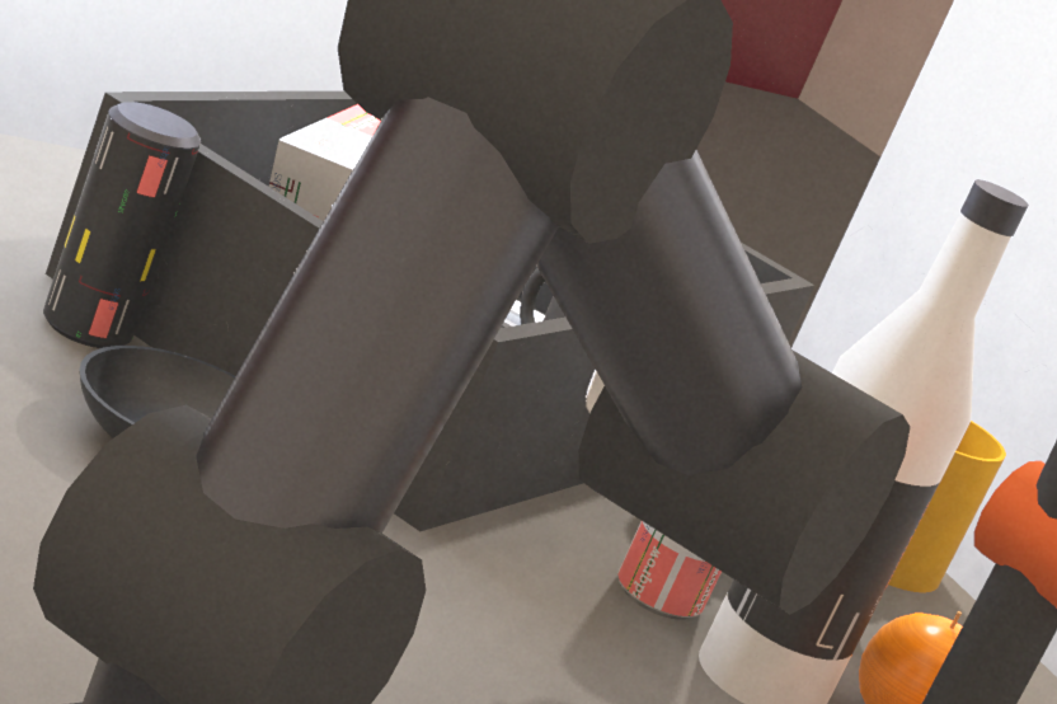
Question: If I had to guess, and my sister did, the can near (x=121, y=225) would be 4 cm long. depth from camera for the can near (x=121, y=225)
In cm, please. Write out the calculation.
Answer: True size ≈ 14.0 cm
Endpoints: (82, 343), (161, 108)
Apparent size = √((161 − 82)² + (343 − 108)²) = 248 px
Focal length ≈ 2280 px
Depth = focal length × true size ÷ apparent size = 2280 × 14.0 ÷ 248 = 128.7 cm
